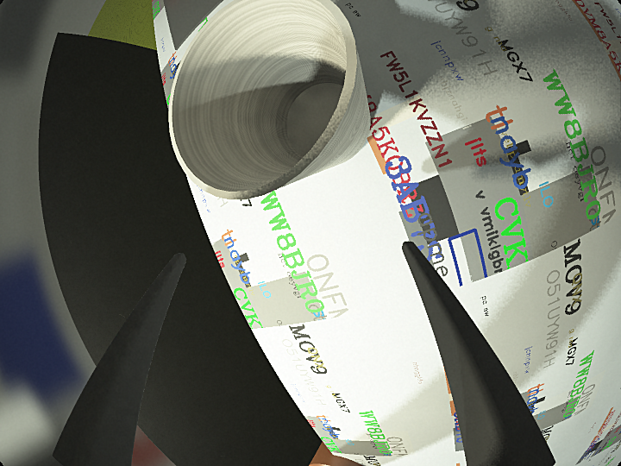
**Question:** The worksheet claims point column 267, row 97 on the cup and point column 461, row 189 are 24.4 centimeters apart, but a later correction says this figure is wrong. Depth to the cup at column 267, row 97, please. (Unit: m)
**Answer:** 0.134

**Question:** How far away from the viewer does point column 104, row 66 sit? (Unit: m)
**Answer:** 0.36

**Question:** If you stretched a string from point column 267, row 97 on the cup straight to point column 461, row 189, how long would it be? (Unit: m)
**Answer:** 0.133

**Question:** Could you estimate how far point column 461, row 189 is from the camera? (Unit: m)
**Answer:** 0.125

